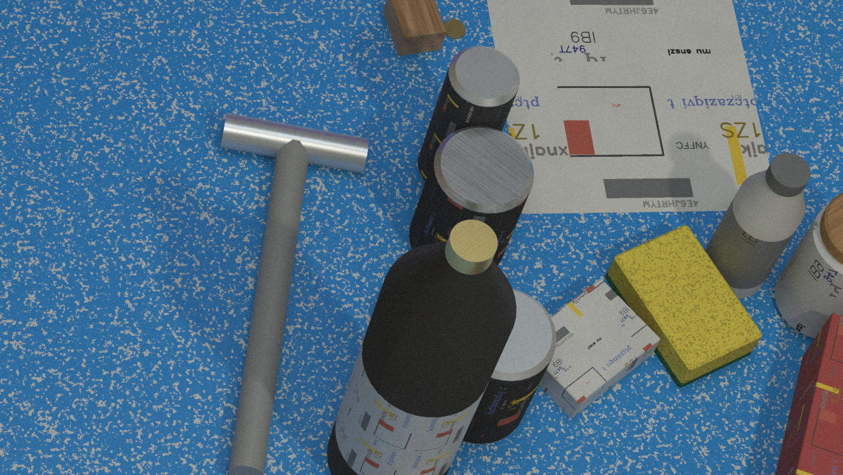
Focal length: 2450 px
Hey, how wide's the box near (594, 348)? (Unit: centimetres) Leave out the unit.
9
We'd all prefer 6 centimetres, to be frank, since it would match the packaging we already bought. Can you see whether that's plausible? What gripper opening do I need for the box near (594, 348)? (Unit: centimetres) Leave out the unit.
9
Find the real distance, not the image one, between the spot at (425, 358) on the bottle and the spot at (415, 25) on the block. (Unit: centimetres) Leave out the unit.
45
